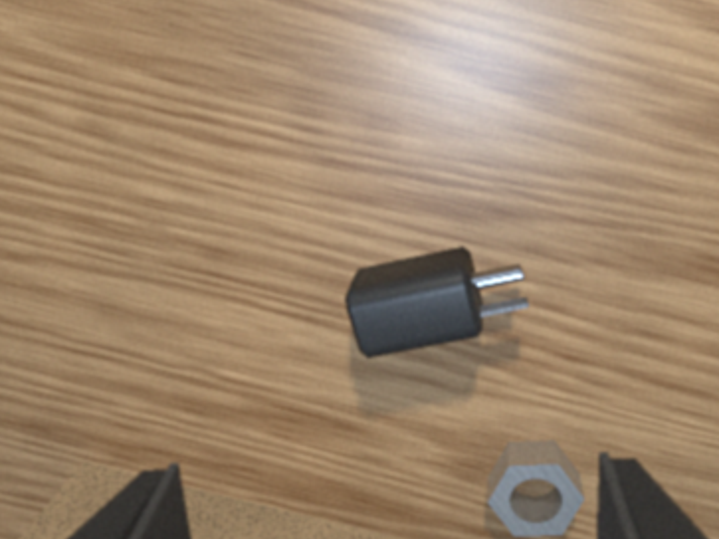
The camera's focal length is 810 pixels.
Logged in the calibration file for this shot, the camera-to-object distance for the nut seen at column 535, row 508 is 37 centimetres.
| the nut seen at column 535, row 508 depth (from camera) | 37 centimetres. |
